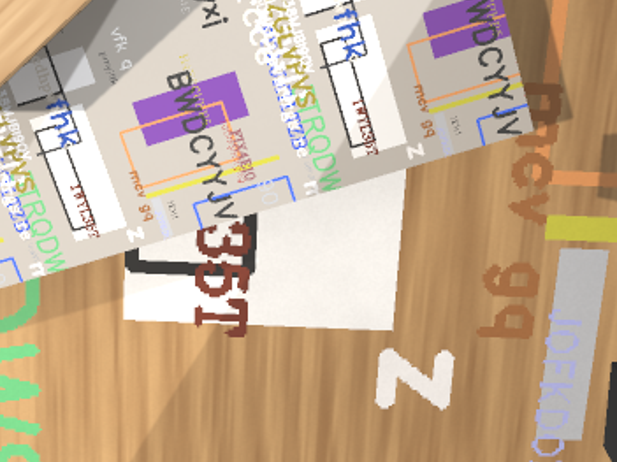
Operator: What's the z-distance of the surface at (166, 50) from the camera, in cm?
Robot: 23
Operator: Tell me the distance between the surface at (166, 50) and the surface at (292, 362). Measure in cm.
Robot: 8
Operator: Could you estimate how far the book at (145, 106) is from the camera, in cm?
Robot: 24
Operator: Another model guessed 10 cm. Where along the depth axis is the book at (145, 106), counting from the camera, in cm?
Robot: 24
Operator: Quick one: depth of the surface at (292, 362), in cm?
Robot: 27
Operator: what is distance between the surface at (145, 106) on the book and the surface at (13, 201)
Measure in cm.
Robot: 4
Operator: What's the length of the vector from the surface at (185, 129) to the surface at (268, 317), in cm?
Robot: 5
